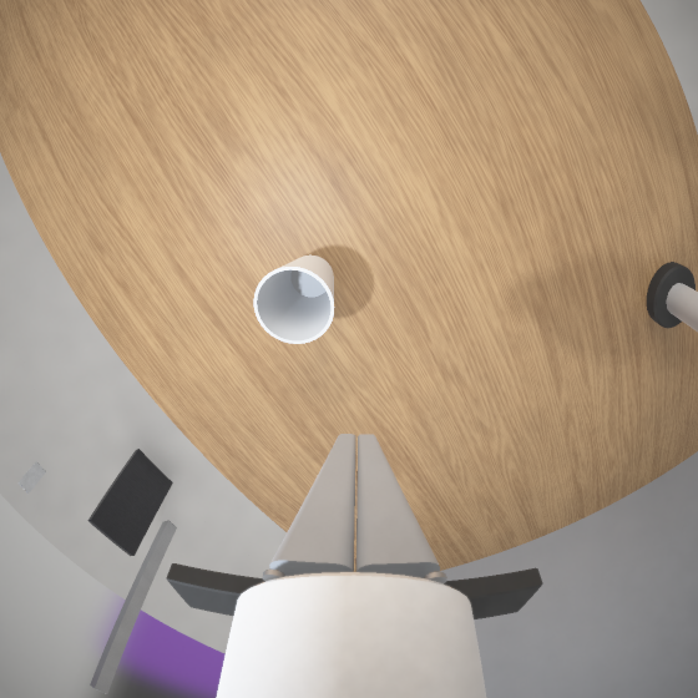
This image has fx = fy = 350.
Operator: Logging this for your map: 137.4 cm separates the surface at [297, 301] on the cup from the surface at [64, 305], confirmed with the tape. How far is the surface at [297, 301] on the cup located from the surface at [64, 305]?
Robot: That's given as 137.4 cm.
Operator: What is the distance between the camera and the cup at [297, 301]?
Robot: 36.9 cm from the camera.
